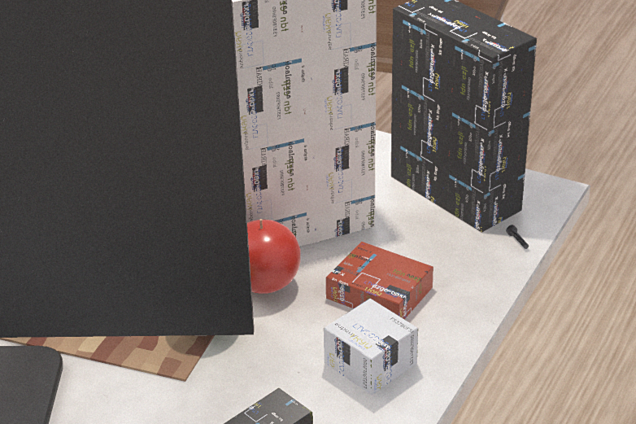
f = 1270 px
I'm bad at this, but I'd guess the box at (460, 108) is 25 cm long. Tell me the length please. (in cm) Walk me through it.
Distance ≈ 135.0 cm
Edge pixels: (448, 212), (466, 5)
Span in pixels = sqrt((466 - 448)^2 + (212 - 5)^2) = 208 px
Actual span = distance * span in pixels / focal length = 135.0 * 208 / 1270 = 22.1 cm
